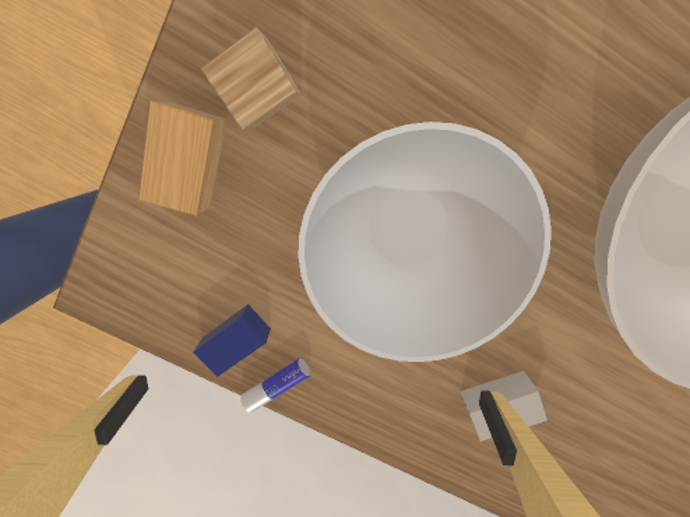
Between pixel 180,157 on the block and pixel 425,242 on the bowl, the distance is 0.145 m.
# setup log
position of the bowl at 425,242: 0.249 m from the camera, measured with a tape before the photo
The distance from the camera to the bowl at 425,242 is 0.249 m.
